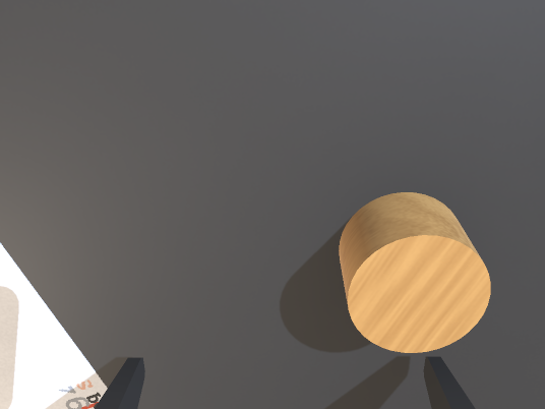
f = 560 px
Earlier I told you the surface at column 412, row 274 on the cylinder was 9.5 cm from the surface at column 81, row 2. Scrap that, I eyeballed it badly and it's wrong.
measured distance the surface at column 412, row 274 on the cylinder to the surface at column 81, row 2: 8.5 cm
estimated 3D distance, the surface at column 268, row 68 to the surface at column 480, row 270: 6 cm
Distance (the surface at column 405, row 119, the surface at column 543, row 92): 2.9 cm
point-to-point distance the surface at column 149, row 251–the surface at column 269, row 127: 4.3 cm
